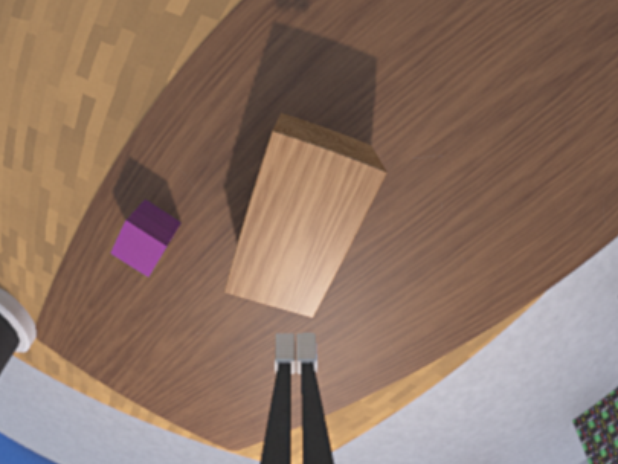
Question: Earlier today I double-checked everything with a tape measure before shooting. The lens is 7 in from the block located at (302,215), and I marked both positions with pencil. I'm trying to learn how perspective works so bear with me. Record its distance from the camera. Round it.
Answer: 7 in.

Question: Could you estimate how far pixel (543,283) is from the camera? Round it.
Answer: 10 in.

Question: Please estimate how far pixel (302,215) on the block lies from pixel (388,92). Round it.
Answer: 4 in.

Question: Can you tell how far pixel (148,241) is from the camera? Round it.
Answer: 8 in.

